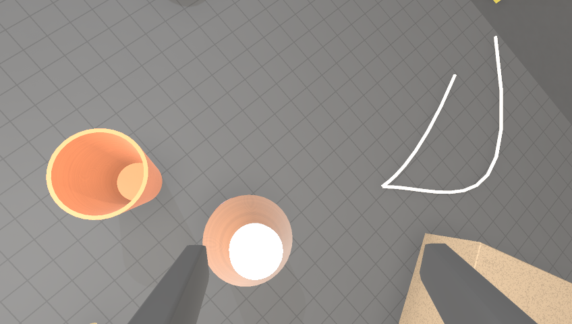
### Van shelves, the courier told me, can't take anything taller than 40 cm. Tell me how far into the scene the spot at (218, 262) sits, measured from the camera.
It's roughly 19.7 cm from the lens.

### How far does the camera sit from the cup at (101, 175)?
About 27.6 cm from the camera.

